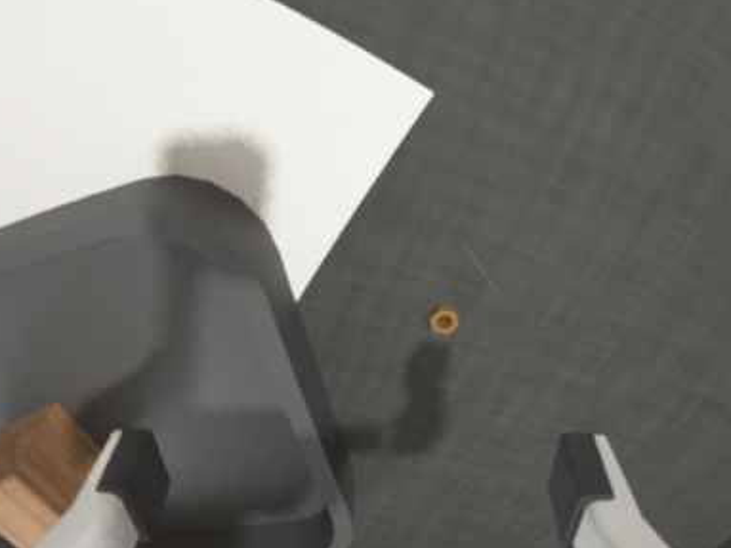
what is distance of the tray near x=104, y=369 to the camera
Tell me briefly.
About 226 mm.

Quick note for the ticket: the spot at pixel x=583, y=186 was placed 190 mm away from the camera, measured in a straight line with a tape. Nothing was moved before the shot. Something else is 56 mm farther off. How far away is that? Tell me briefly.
That comes to 246 mm.

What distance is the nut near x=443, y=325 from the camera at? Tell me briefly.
The camera is 216 mm from the nut near x=443, y=325.

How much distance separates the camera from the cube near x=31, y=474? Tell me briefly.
The camera is 203 mm from the cube near x=31, y=474.

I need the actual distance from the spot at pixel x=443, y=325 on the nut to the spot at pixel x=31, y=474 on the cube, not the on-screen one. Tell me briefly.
181 mm

